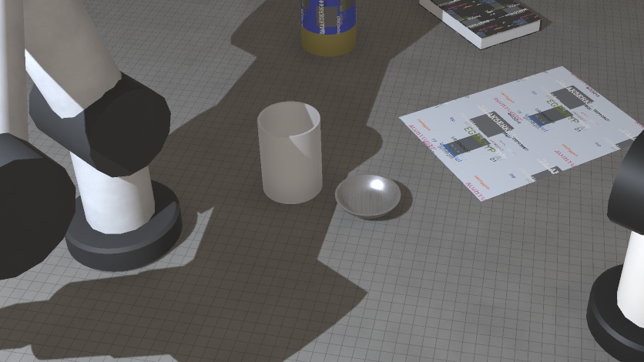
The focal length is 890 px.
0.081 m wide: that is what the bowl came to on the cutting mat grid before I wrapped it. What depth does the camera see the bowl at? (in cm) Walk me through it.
Real size ~ 8.1 cm, as given
Endpoints: (335, 196), (400, 196)
Apparent size = 400 - 335 = 65 px
Distance = focal length * real size / apparent size = 890 * 8.1 / 65 = 110.9 cm
